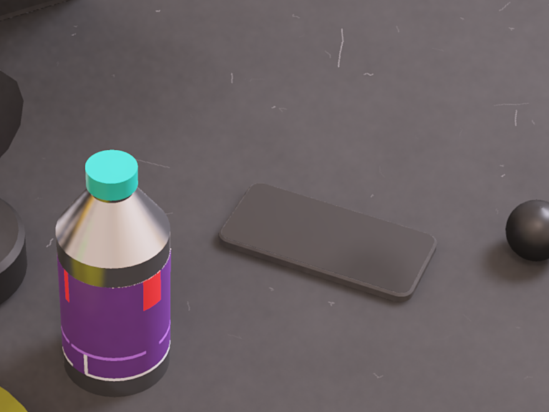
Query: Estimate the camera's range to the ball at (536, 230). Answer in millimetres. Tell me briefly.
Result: In camera coordinates, the ball at (536, 230) has a depth of 1093 millimeters.
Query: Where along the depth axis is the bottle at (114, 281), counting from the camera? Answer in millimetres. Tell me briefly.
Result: Measured from the camera, the bottle at (114, 281) is 944 millimeters away.
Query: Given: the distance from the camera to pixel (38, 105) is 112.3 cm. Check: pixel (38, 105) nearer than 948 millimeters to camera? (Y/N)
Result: N
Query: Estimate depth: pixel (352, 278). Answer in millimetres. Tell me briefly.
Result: The camera sees pixel (352, 278) at a depth of 995 millimeters.
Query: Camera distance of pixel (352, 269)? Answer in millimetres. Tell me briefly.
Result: The z-distance from the camera to pixel (352, 269) is 1000 millimeters.
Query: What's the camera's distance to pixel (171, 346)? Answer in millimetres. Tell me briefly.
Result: The camera is separated from pixel (171, 346) by 955 millimeters.
